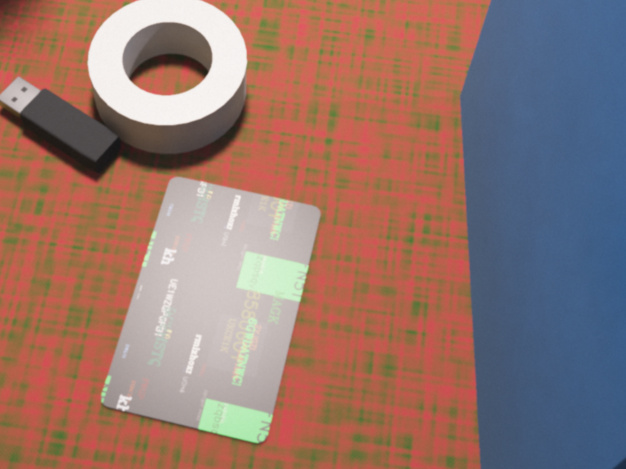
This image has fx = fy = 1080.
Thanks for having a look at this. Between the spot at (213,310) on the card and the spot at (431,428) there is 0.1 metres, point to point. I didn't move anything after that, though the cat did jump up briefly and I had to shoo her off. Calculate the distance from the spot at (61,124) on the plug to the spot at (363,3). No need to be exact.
0.16 metres
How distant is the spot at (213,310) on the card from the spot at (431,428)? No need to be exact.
0.1 metres
